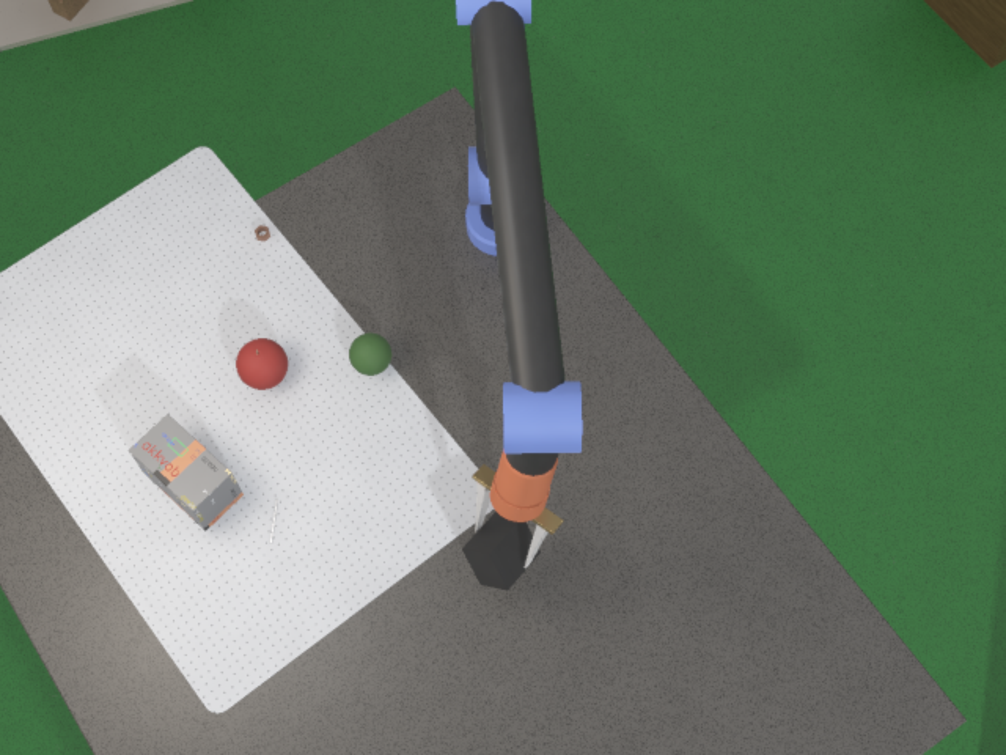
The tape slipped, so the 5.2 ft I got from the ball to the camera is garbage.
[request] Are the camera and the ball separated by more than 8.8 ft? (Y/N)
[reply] N.
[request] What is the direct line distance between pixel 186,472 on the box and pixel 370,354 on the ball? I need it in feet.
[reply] 0.9
